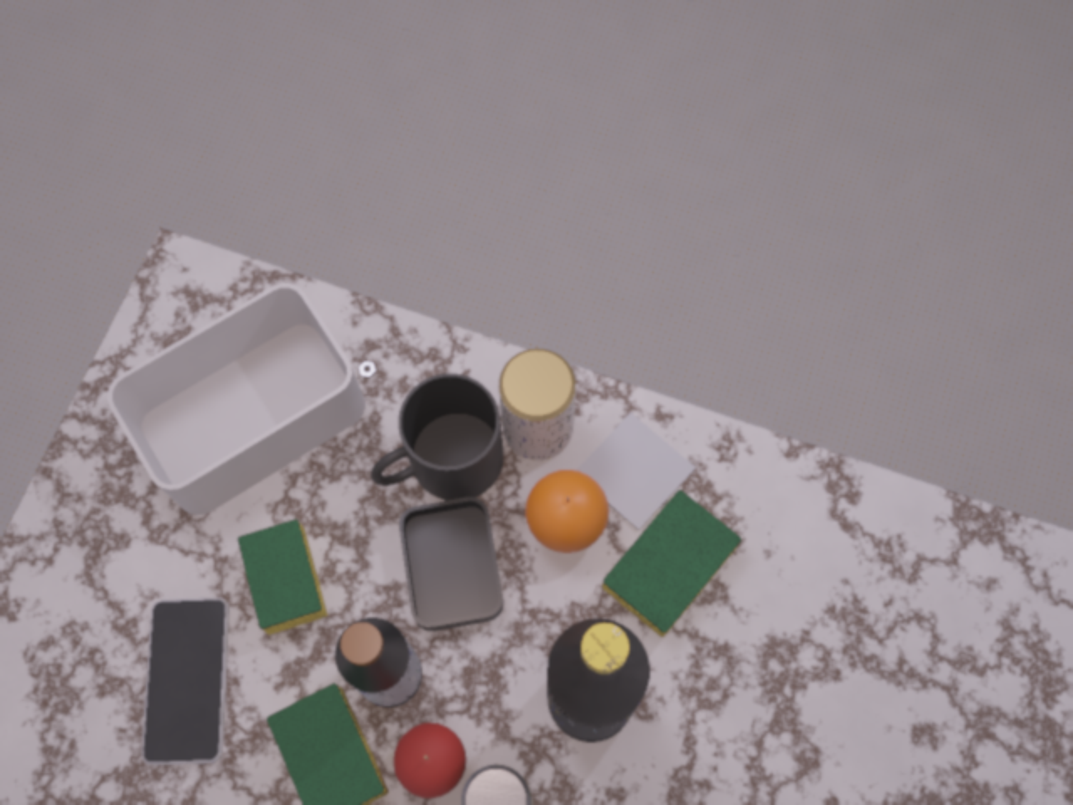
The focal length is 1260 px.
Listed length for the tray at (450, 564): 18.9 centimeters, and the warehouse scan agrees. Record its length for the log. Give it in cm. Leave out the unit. 18.9
